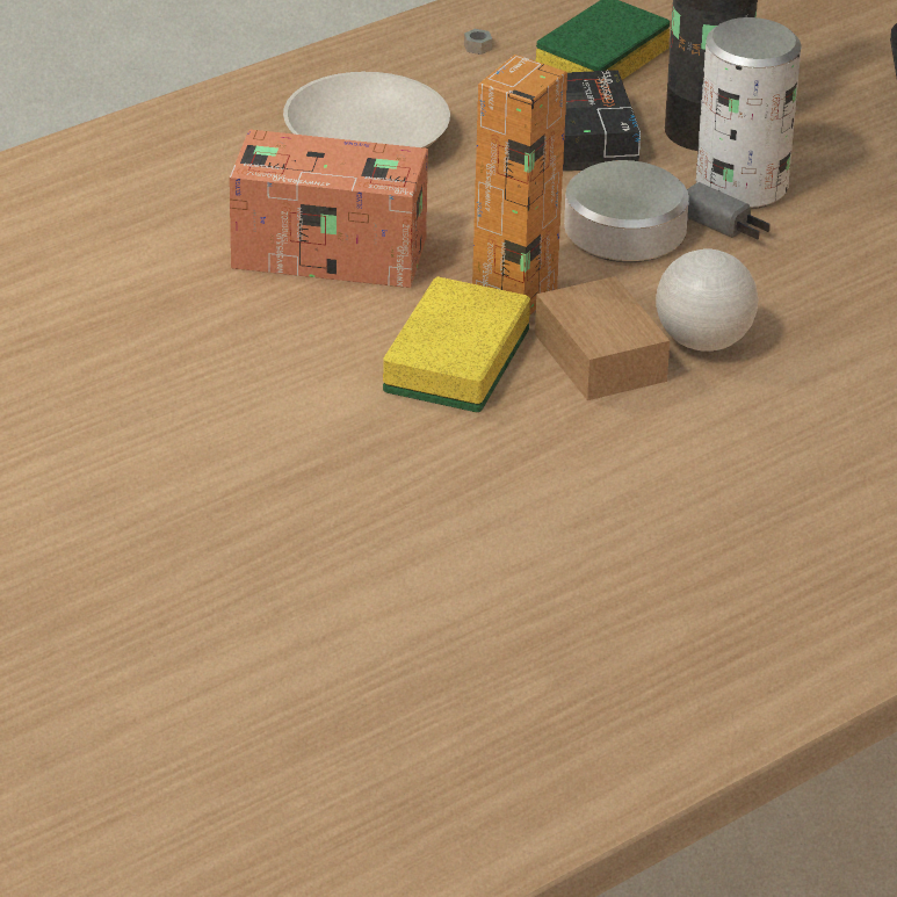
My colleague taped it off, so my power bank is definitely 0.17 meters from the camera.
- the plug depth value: 2.38 meters
